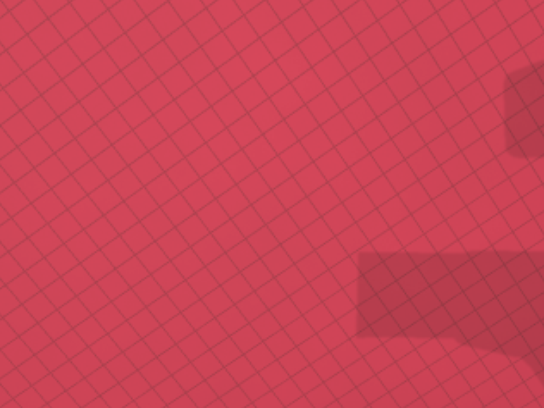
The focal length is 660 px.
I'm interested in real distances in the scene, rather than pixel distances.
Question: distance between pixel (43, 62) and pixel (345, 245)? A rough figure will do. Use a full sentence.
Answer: A string stretched from pixel (43, 62) to pixel (345, 245) would measure 0.11 m.

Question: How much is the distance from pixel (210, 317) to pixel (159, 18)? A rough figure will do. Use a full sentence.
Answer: Measured in 3D, the distance from pixel (210, 317) to pixel (159, 18) is 0.1 m.

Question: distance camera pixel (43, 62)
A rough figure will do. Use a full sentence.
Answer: Seen from the camera, pixel (43, 62) lies at a depth of 0.21 m.

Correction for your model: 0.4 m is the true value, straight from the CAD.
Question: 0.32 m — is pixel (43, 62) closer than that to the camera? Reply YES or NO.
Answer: NO

